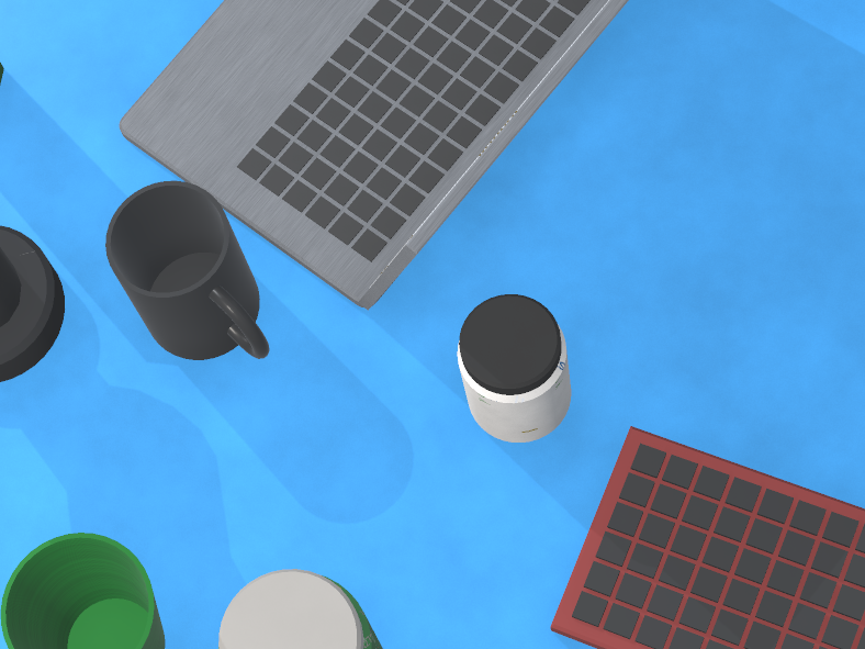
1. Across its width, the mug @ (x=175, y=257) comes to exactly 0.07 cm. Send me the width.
I think there's been a mix-up: it looks like 0.07 m, not 0.07 cm.
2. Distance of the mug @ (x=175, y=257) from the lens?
approx. 1.42 m
